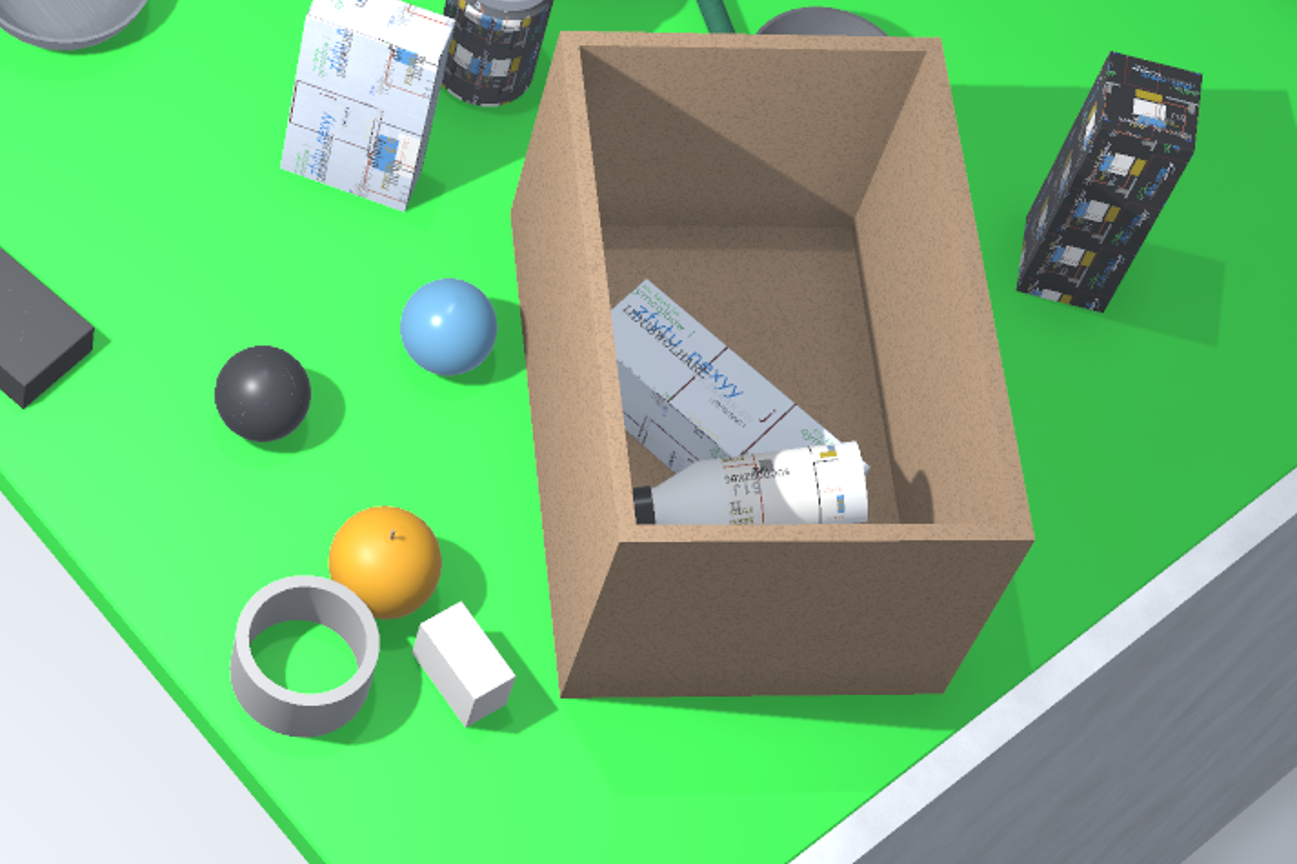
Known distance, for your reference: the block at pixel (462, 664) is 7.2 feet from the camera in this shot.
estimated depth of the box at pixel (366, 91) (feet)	7.6
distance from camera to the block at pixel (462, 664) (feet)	7.2
